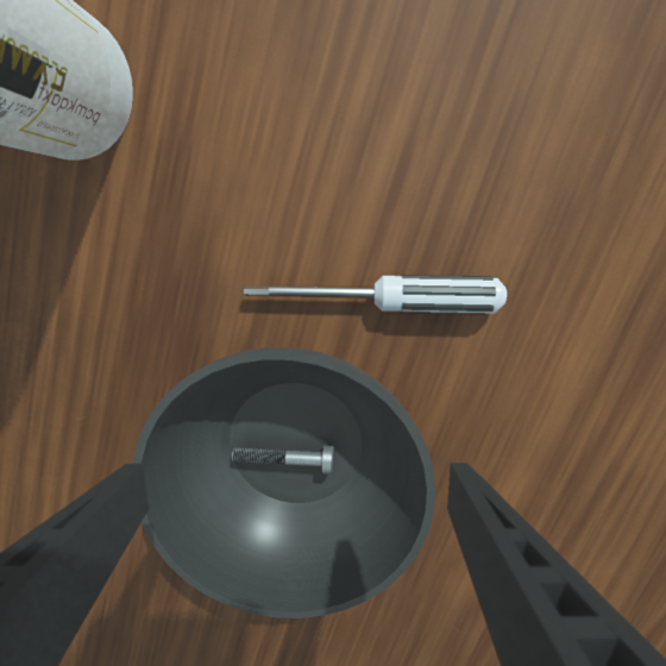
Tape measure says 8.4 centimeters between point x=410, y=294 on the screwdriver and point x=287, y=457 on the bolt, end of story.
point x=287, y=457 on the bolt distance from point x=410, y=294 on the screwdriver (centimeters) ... 8.4
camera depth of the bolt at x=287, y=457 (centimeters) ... 17.5
